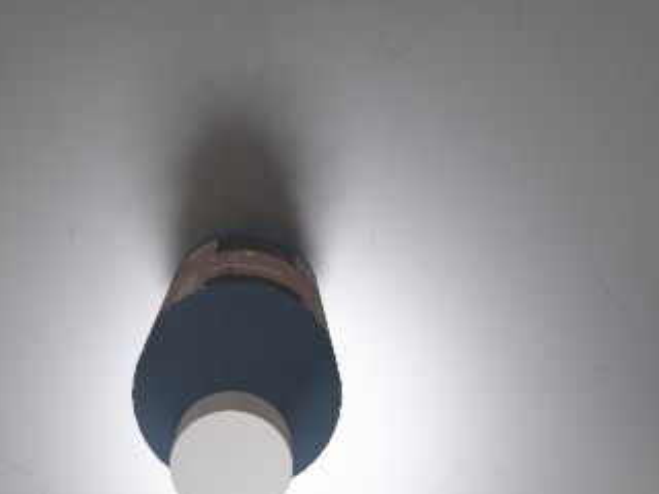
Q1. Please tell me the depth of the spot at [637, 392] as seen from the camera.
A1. 38.2 centimetres.

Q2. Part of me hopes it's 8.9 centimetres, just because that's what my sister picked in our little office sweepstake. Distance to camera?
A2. 38.2 centimetres.

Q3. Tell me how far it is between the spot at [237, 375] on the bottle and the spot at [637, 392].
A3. 22 centimetres.

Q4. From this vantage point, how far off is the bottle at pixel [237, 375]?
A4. 22.8 centimetres.

